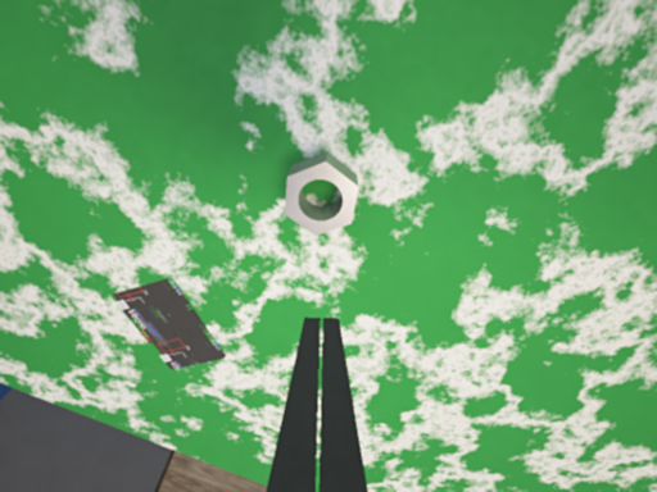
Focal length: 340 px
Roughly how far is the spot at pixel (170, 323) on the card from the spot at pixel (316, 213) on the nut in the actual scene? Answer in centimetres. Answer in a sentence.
Going straight from the spot at pixel (170, 323) on the card to the spot at pixel (316, 213) on the nut covers 15.5 cm.

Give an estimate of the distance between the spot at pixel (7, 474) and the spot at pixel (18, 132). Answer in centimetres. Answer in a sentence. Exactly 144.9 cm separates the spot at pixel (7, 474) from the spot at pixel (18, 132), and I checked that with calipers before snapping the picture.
The 3D distance between the spot at pixel (7, 474) and the spot at pixel (18, 132) comes to 144.9 cm.

